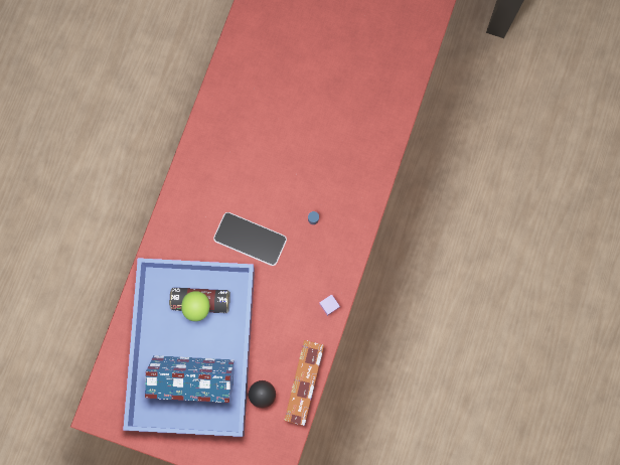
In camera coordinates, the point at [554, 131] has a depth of 3.17 m.
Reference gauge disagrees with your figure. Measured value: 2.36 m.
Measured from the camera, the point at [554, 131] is 2.36 m away.
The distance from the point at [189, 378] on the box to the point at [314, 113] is 0.52 m.
